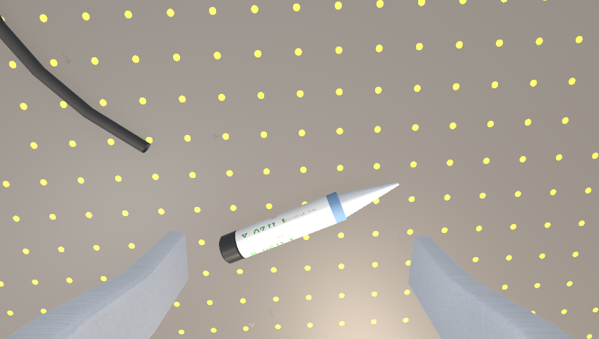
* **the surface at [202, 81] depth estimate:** 14.6 cm
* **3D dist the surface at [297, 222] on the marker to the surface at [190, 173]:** 6.2 cm
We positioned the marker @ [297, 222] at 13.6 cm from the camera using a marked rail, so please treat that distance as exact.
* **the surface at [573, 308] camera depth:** 16.7 cm
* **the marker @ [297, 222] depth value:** 13.6 cm
